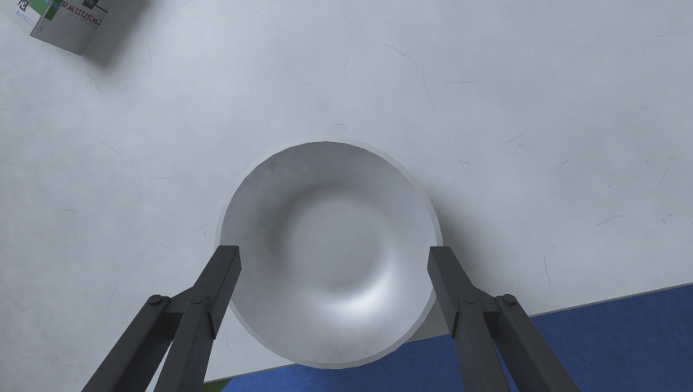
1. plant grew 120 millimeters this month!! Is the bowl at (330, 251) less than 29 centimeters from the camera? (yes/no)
Yes.
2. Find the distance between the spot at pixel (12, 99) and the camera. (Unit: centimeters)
About 25.9 centimeters.
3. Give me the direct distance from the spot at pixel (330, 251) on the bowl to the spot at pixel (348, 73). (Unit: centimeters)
About 10.7 centimeters.
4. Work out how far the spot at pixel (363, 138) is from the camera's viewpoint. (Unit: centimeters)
About 21.8 centimeters.
